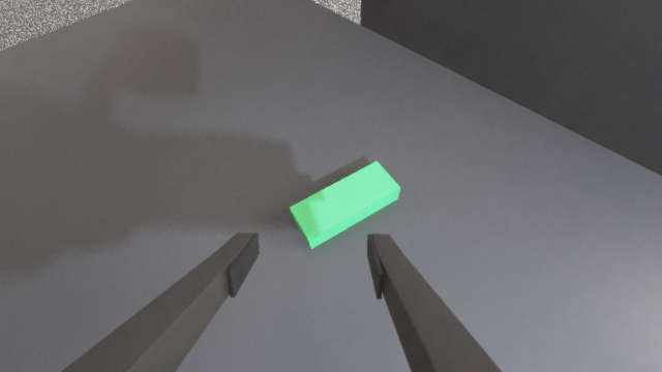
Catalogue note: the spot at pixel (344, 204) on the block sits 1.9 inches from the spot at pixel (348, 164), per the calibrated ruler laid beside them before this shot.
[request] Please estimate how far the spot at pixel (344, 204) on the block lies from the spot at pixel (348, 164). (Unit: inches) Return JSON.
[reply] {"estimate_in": 1.9}
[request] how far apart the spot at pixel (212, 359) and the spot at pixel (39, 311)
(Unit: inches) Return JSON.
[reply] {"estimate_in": 4.9}
